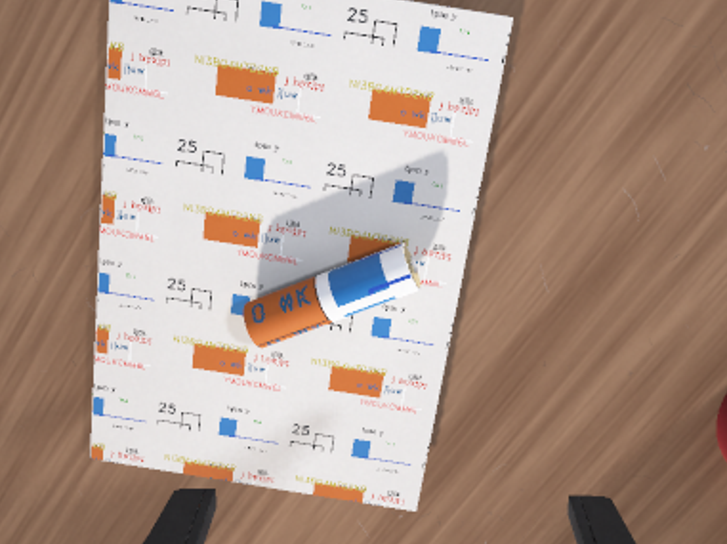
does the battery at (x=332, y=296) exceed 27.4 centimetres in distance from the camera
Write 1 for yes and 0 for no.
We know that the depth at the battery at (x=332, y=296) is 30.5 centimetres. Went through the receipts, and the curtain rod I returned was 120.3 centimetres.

1.

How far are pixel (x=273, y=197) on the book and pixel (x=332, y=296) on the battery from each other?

5.1 centimetres.

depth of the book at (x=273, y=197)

31.2 centimetres.

